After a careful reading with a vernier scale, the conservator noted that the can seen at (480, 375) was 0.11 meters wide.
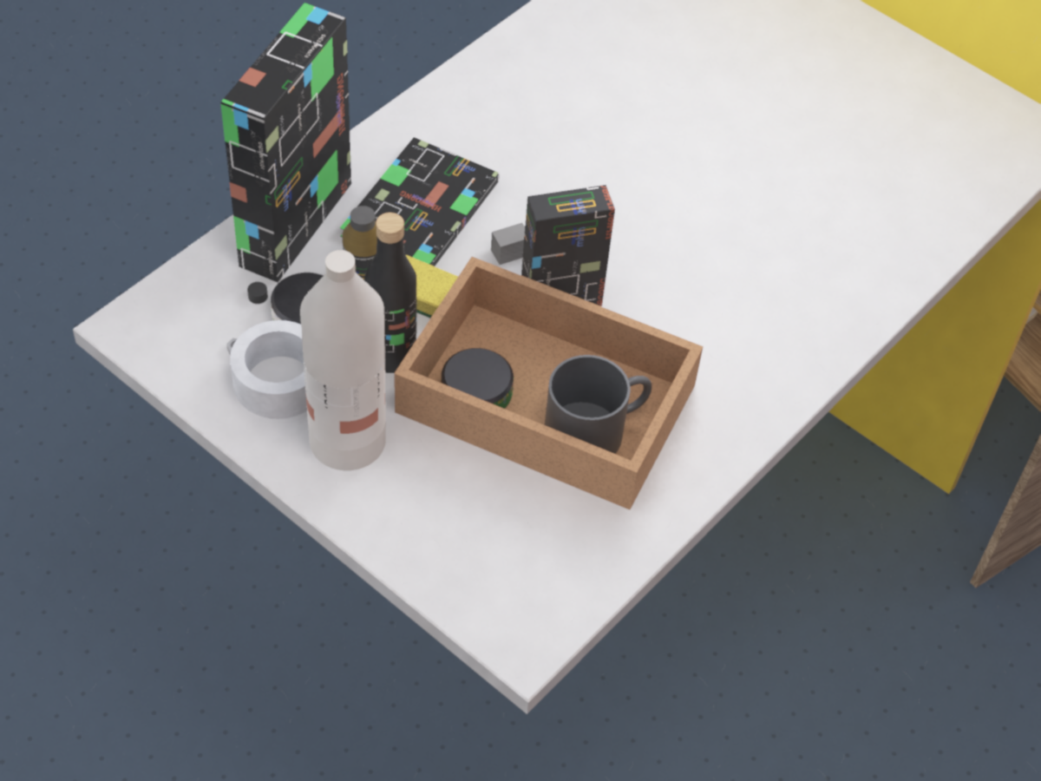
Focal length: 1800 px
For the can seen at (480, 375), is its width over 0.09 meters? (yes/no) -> Yes.
